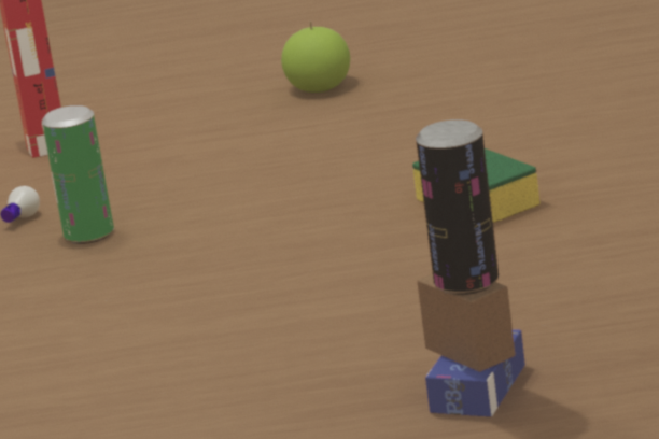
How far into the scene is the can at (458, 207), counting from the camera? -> approximately 1.82 meters
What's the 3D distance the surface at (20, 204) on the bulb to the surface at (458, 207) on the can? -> approximately 0.71 meters
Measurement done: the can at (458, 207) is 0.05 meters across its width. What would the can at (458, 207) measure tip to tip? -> approximately 0.14 meters
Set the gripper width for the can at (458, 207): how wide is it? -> 0.05 meters
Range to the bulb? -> approximately 2.34 meters
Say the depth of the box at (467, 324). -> approximately 1.79 meters
